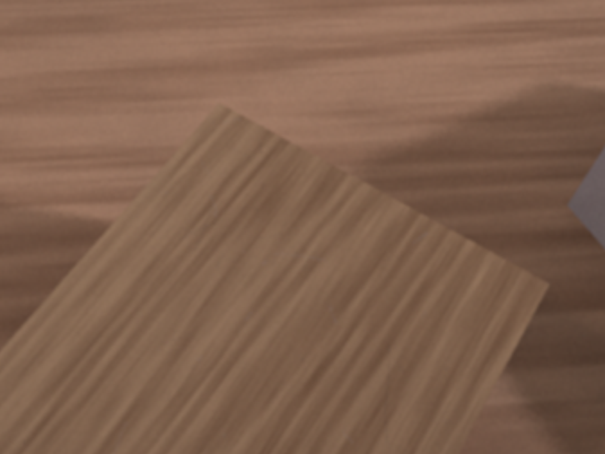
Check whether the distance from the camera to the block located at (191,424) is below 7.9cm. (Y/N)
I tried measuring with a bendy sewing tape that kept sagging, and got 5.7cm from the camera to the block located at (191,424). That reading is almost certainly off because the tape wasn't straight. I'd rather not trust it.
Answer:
N
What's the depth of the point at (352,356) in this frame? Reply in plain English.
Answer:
The point at (352,356) has a depth from the camera of 11.6cm.
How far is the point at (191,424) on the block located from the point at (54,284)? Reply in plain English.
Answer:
Straight-line distance, the point at (191,424) on the block to the point at (54,284): 6.3cm.
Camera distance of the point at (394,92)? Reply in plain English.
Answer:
The scene depth at the point at (394,92) is 19.3cm.
